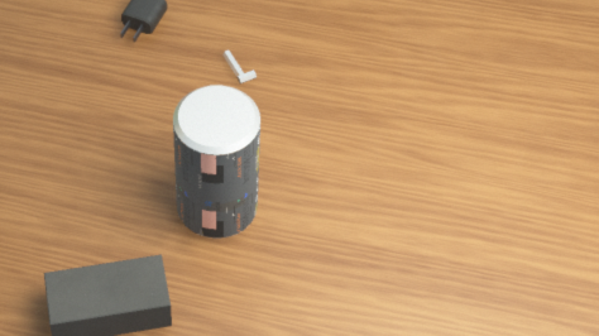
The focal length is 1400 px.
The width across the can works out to 0.064 metres.
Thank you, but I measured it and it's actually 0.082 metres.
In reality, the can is 0.082 metres wide.
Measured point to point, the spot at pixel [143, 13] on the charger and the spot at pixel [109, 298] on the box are 0.387 metres apart.
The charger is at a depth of 1.623 metres.
